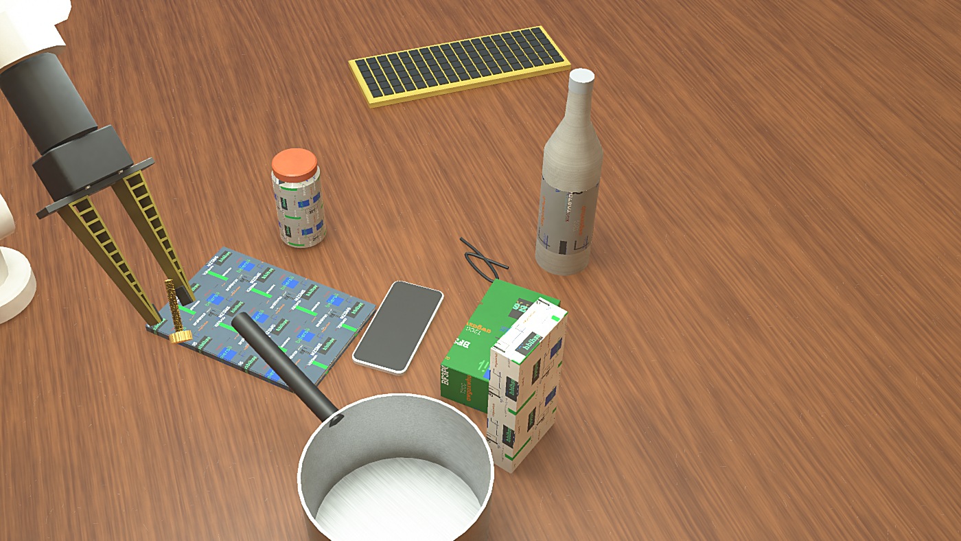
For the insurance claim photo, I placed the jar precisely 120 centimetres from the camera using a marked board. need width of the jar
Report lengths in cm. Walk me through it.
Depth = 120.0 cm (your figure)
Edge pixels: (275, 201), (322, 194)
Size in the image = sqrt((322 - 275)**2 + (201 - 194)**2) = 48 px
Focal length ~ 1040 px
Real size = depth * size in the image / focal length = 120.0 * 48 / 1040 = 5.5 cm
